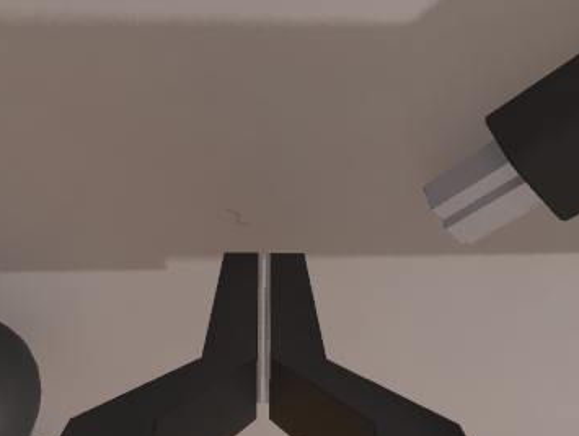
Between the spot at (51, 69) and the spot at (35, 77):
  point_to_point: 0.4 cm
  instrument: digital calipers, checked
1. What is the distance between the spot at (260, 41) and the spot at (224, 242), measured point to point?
approximately 5.2 cm
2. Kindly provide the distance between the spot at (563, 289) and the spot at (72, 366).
approximately 14 cm
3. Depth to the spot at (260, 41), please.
approximately 9.2 cm
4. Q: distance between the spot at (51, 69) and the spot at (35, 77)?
0.4 cm
